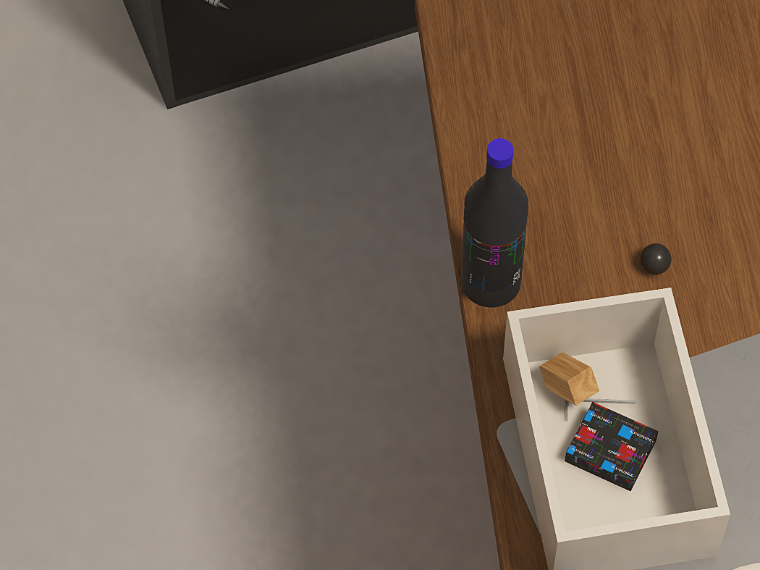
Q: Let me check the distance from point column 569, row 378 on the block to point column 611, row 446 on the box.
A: About 0.1 m apart.
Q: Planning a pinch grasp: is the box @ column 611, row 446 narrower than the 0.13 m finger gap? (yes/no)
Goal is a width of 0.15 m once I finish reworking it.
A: Yes.
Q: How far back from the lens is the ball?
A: The depth is 2.78 m.
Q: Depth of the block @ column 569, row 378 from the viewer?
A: Depth: 2.65 m.
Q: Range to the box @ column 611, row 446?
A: It's about 2.65 m away.
